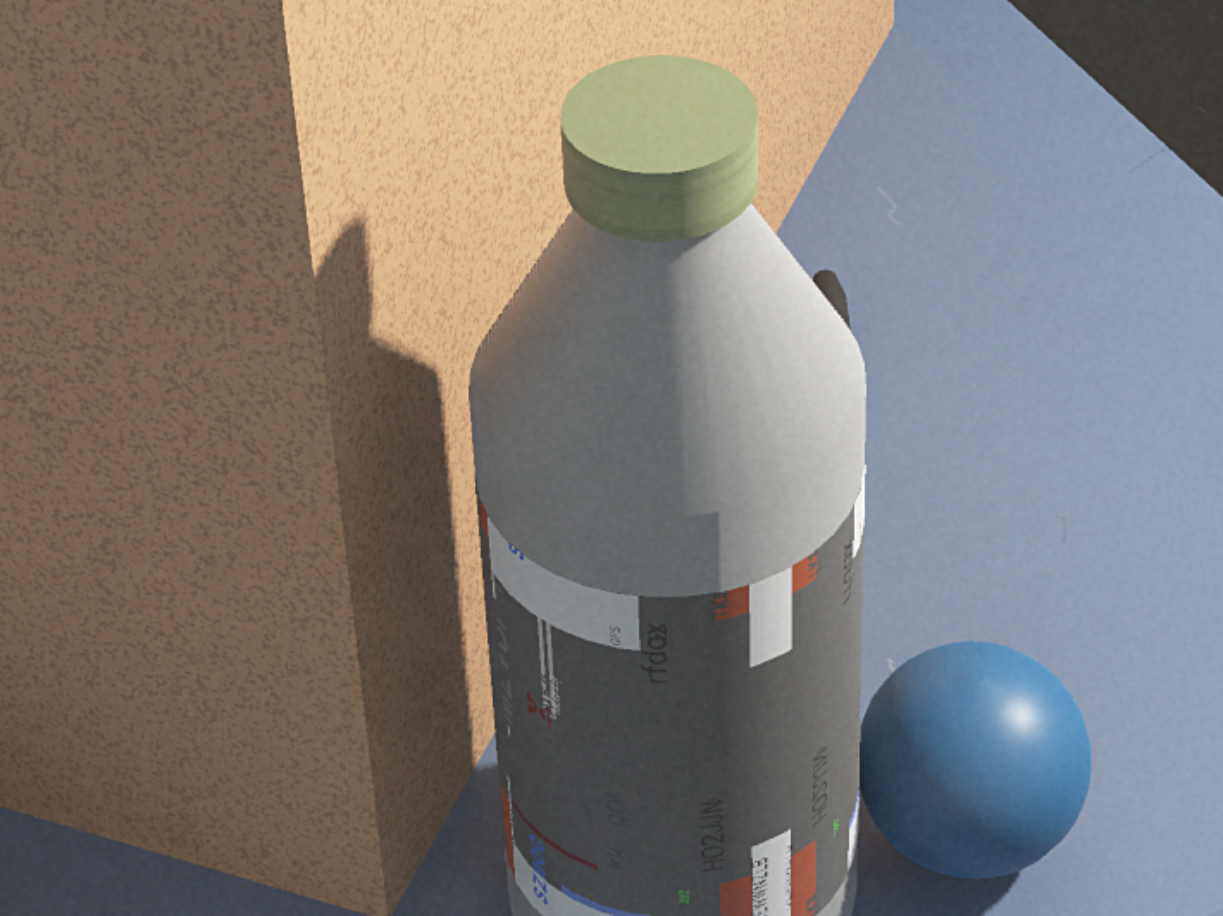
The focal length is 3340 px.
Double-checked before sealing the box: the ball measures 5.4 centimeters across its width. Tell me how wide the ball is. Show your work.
Real size ≈ 5.4 cm (given)
There's nothing to calculate: the width is 5.4 cm.
